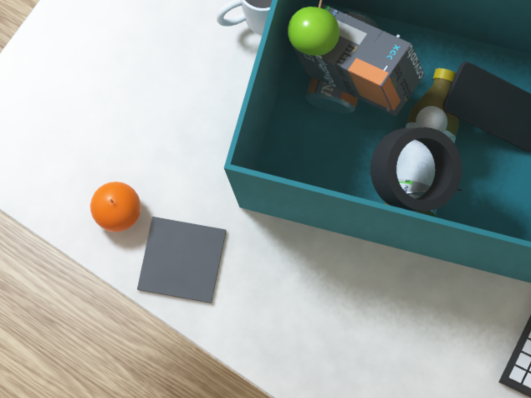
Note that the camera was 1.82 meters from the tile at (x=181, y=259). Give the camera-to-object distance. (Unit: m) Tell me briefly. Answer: Depth: 1.82 meters.
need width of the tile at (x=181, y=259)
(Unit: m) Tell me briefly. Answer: 0.07 meters
